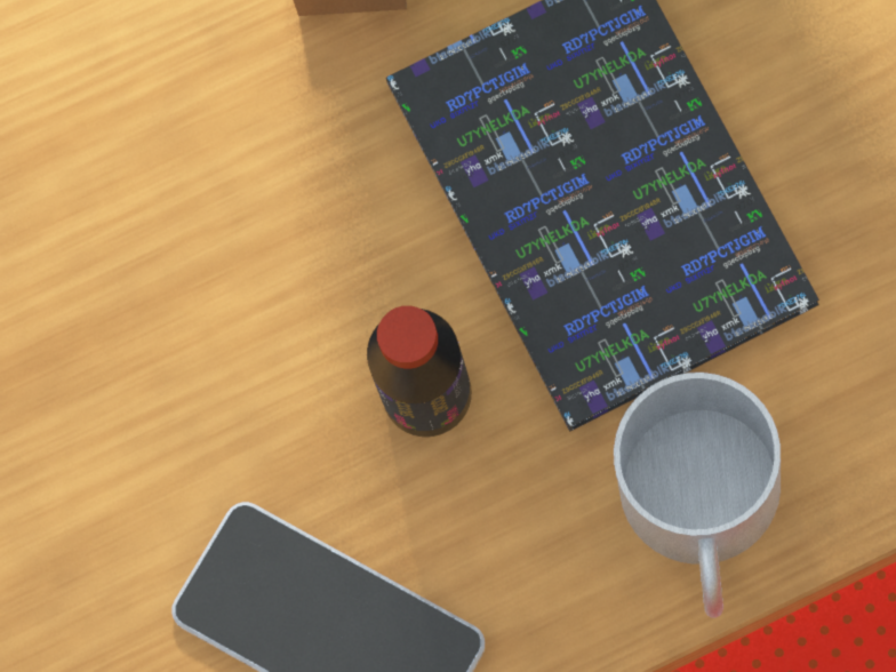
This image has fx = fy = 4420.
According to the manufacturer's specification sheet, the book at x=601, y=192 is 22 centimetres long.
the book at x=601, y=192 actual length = 22 centimetres.
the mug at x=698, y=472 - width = 9 centimetres.
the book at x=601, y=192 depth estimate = 237 centimetres.
